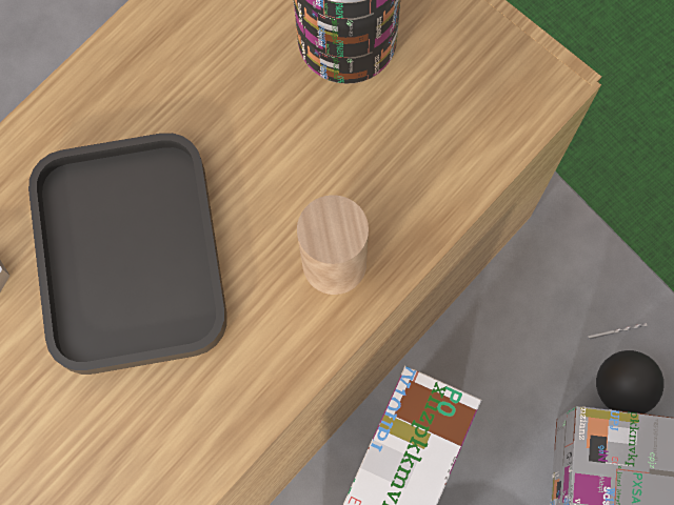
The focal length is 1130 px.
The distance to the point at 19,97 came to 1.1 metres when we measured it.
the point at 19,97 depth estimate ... 1.1 metres.
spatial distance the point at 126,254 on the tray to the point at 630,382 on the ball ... 0.464 metres.
